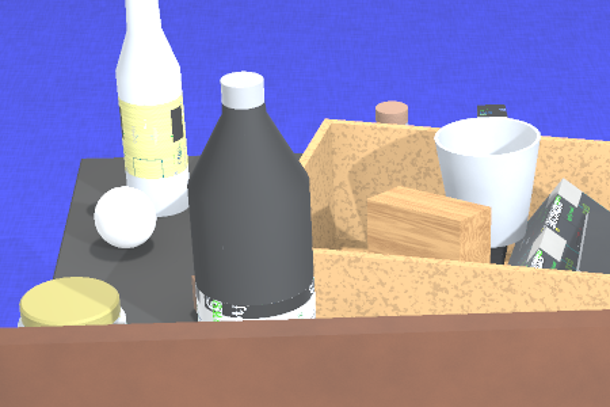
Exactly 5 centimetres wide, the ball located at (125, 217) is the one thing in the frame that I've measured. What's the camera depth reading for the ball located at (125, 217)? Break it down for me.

Actual span = 5.0 cm (your figure)
Opposite edges: (95, 217), (155, 217)
Apparent span = 155 - 95 = 60 px
Focal length ~ 1970 px
Distance = focal length * actual span / apparent span = 1970 * 5.0 / 60 = 164.2 cm
